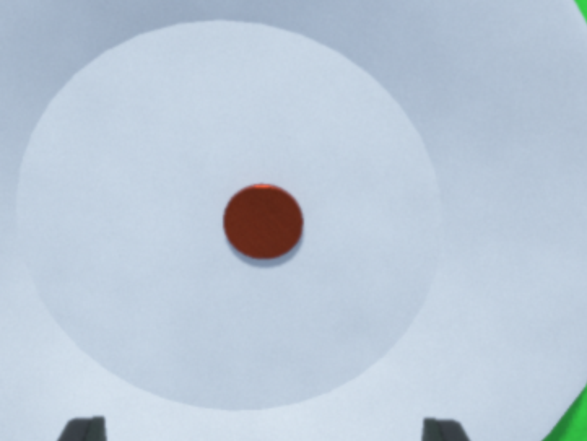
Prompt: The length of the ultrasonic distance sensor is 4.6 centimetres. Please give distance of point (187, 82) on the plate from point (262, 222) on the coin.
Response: 4.5 centimetres.

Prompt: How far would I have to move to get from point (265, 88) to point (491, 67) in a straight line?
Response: 5.8 centimetres.

